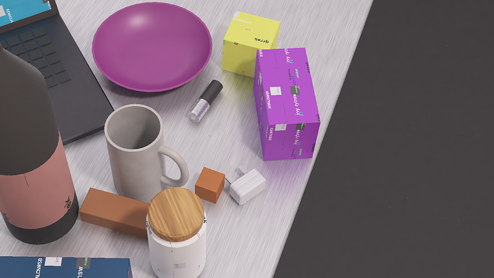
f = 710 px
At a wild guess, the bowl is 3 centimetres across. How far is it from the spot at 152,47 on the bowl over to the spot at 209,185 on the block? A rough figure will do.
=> 26 centimetres
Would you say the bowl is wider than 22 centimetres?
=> No
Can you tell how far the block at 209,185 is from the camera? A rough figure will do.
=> 86 centimetres
